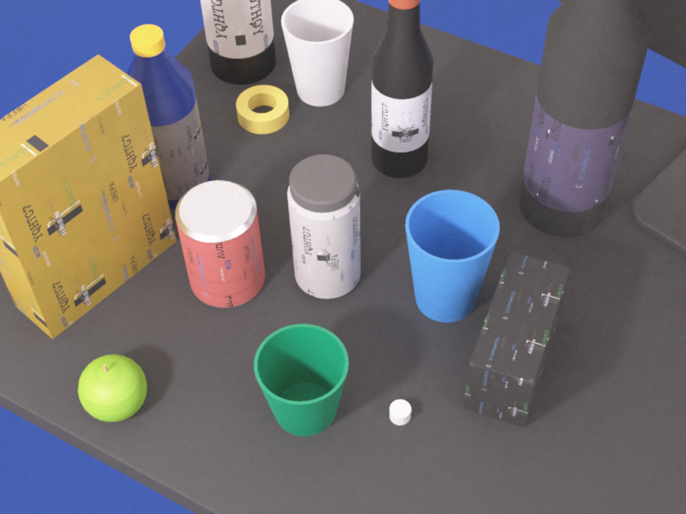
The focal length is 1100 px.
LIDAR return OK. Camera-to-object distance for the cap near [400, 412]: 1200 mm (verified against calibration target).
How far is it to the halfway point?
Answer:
Going by the figure you gave, it's 600 mm.
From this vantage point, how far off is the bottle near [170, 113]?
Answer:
The range from the camera to the bottle near [170, 113] is 1275 mm.
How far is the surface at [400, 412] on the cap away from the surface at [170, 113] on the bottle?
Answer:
Straight-line distance, the surface at [400, 412] on the cap to the surface at [170, 113] on the bottle: 434 mm.
